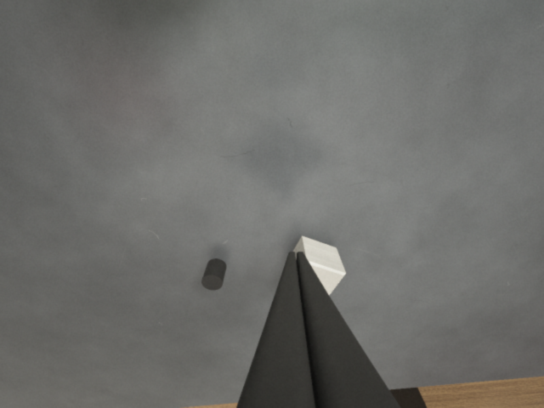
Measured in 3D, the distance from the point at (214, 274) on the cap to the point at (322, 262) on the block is 7.3 centimetres.
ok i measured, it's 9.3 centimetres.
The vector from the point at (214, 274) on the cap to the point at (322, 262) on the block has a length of 9.3 centimetres.
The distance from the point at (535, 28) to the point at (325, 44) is 12.4 centimetres.
